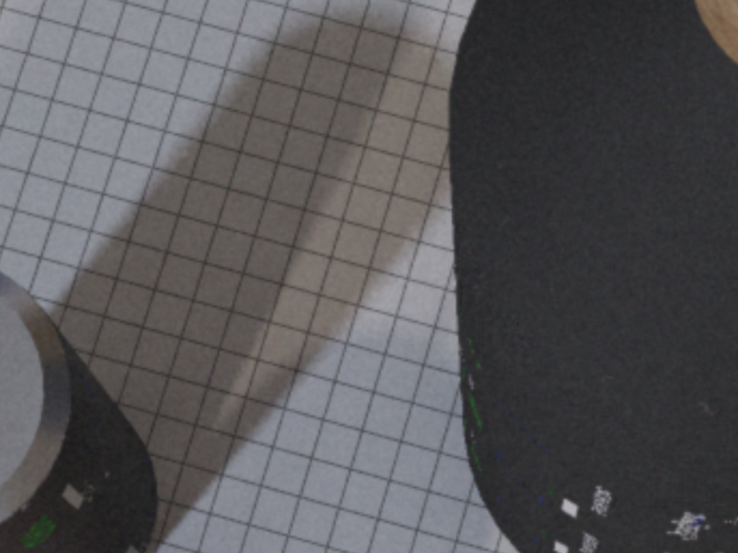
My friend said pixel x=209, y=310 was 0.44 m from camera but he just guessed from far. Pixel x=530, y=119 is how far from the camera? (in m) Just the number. 0.345
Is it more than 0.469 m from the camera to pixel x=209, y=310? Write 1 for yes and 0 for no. 1
